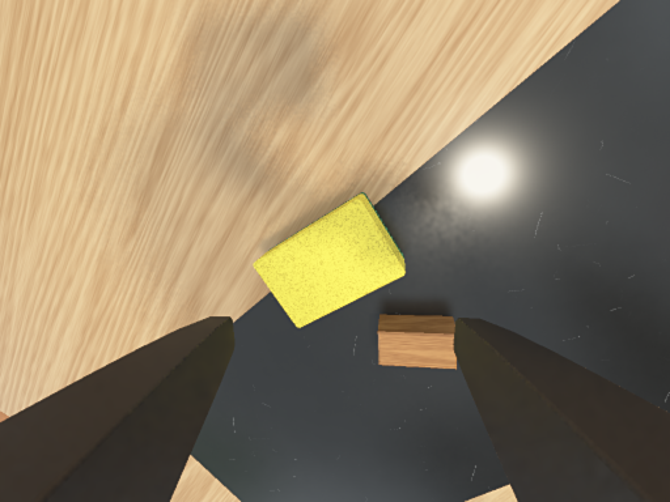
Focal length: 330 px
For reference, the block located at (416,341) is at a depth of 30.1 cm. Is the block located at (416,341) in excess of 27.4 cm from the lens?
Yes
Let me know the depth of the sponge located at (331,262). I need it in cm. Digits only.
28.5
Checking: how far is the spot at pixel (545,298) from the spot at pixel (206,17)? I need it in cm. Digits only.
38.8
